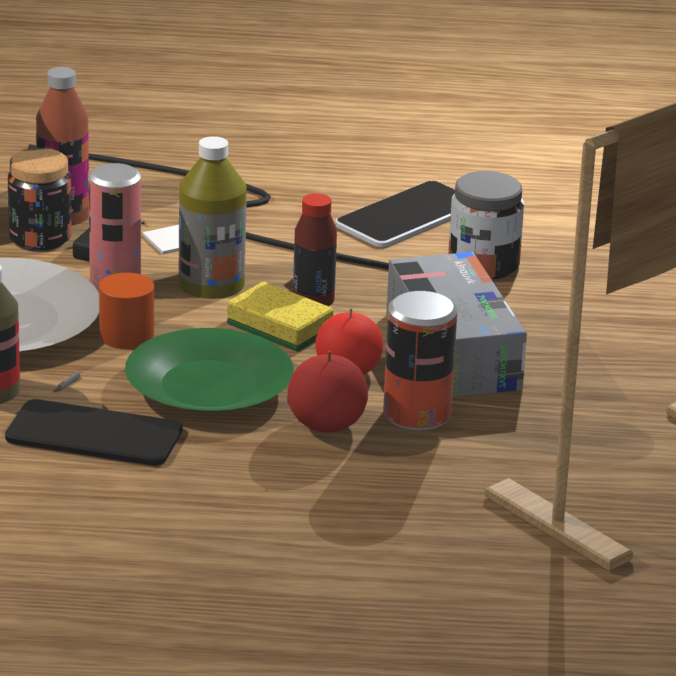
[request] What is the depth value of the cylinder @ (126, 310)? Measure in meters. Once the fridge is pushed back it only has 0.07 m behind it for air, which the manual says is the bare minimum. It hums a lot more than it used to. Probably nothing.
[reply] 2.85 m
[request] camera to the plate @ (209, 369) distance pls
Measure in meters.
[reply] 2.84 m
